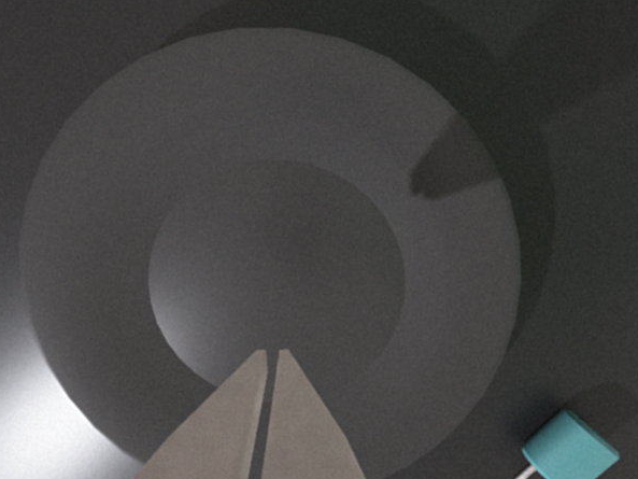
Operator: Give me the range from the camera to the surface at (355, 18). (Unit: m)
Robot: Depth: 0.156 metres.
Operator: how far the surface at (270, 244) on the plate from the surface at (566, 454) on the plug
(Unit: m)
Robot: The distance is about 0.213 metres.
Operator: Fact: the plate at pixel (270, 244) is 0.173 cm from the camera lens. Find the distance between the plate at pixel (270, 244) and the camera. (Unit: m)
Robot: About 0.173 metres, going by the photo. Is 0.173 cm a typo?
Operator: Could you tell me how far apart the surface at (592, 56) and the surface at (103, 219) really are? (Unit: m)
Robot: Just about 0.26 metres.
